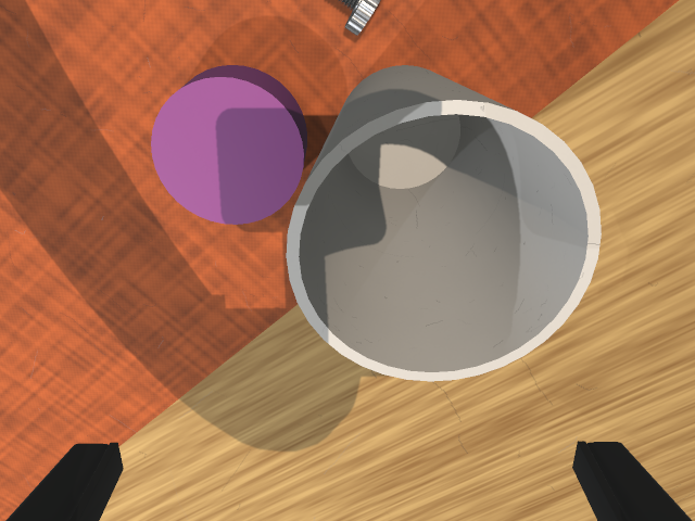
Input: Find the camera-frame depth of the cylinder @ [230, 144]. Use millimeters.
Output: approx. 217 mm
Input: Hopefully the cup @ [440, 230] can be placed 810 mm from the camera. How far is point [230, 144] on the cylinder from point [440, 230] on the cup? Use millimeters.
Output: approx. 83 mm
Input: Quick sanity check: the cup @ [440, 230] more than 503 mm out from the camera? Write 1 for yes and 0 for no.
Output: 0
